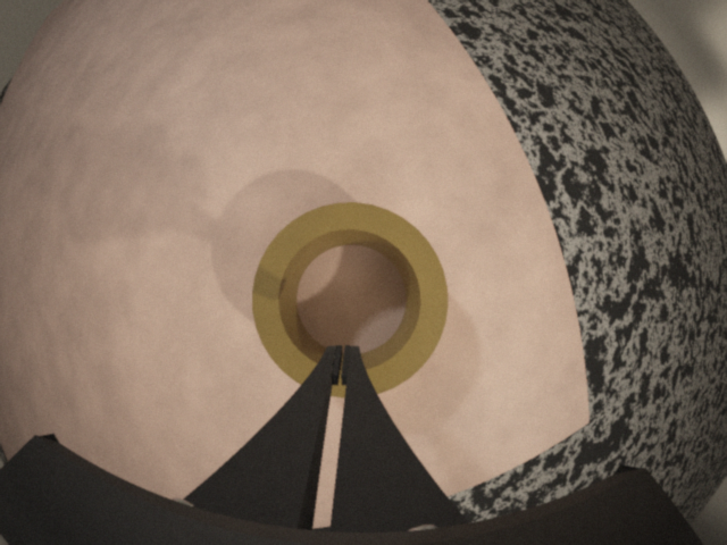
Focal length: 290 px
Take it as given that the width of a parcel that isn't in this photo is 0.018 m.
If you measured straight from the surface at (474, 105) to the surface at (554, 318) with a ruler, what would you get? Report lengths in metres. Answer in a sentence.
The distance is about 0.195 meters.
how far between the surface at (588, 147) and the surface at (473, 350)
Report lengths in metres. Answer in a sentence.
It comes to 1.605 meters.
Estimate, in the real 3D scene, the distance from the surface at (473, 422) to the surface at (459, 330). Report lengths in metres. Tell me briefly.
Roughly 0.076 meters.
